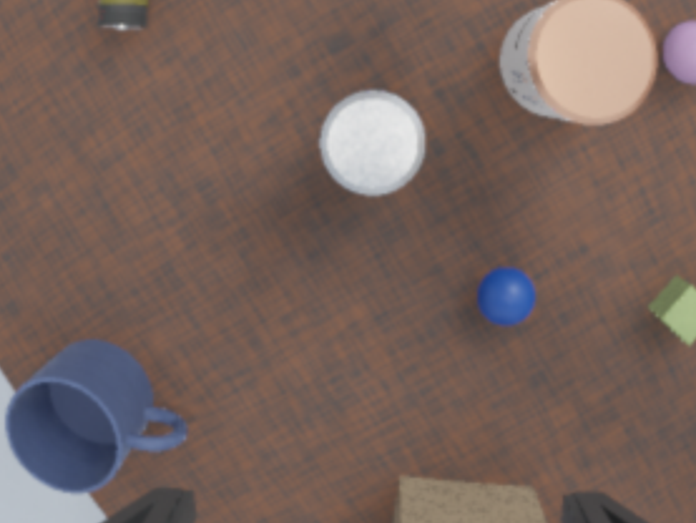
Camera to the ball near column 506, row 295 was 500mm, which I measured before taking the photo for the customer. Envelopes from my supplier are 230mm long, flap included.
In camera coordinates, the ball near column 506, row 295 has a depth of 500mm.
